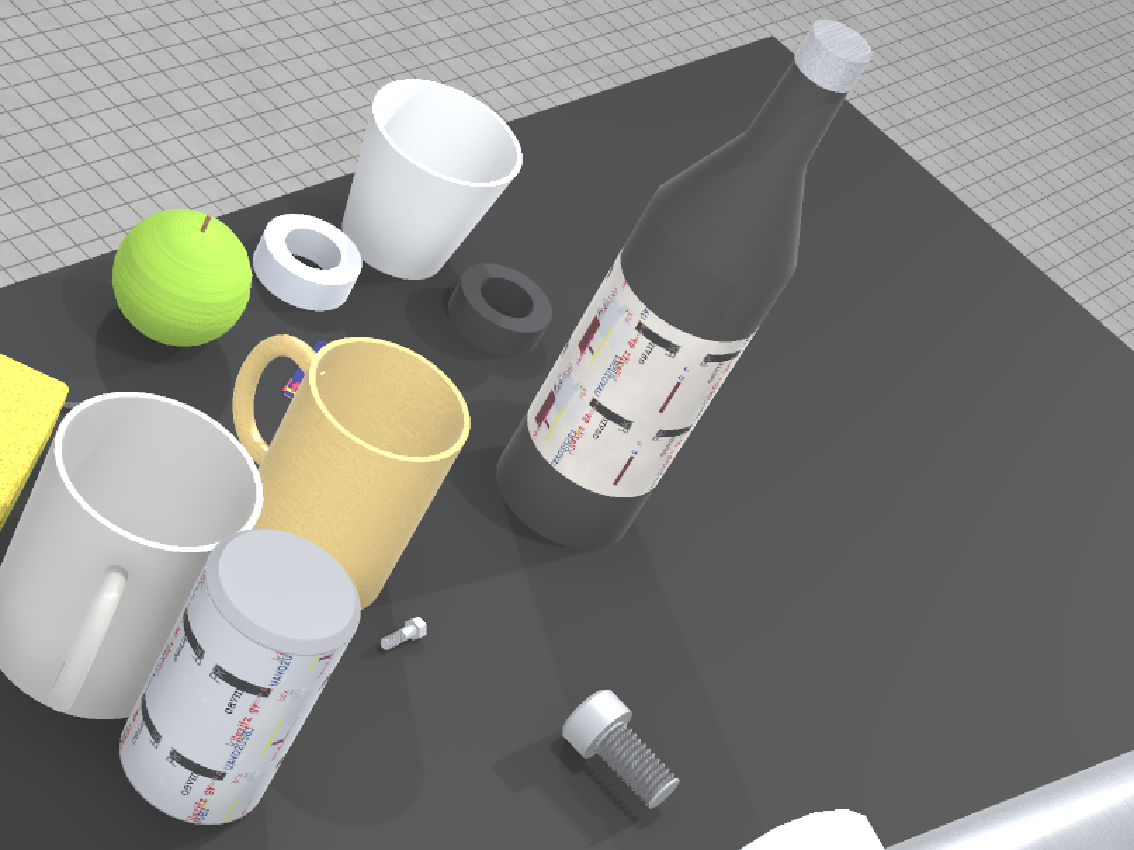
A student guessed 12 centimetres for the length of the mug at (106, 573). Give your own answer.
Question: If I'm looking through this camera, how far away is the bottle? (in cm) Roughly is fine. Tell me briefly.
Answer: Approximately 118 centimetres.

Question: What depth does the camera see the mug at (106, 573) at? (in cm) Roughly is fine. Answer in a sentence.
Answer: Its depth is about 101 centimetres.

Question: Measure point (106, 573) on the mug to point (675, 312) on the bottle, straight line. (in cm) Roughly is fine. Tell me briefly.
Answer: About 32 centimetres, straight-line.

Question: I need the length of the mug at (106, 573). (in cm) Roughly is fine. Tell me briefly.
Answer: Approximately 14 centimetres.

